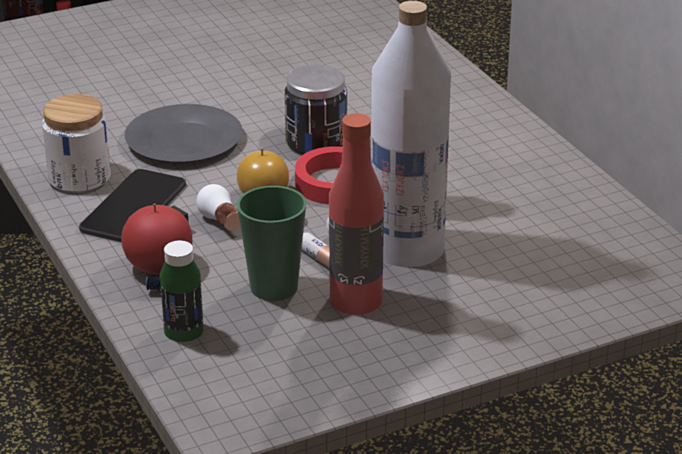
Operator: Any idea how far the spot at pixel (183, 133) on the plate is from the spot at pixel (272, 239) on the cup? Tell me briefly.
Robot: 0.42 m
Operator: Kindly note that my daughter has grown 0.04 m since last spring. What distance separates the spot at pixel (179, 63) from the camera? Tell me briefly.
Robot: Maybe 2.39 m.
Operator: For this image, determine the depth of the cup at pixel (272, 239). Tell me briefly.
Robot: Its depth is about 1.84 m.
